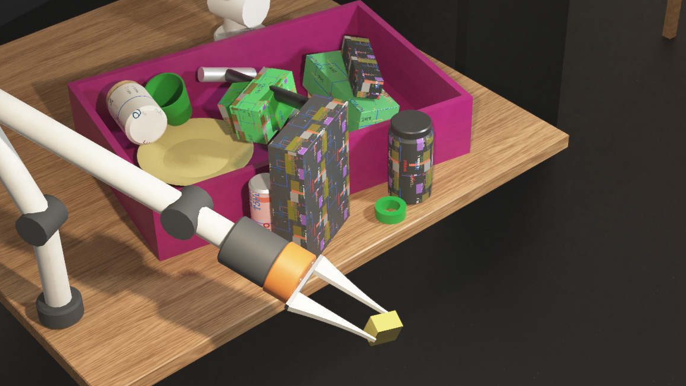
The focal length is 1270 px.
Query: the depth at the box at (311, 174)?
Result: Along the camera's viewing axis, the box at (311, 174) is 6.4 ft out.
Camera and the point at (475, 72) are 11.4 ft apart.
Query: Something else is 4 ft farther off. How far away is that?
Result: That comes to 15.4 ft.
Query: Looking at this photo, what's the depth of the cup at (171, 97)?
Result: The distance from the camera to the cup at (171, 97) is 7.7 ft.
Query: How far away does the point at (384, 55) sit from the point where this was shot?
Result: The camera is separated from the point at (384, 55) by 8 ft.
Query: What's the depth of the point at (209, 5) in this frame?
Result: The point at (209, 5) is at a depth of 8.3 ft.
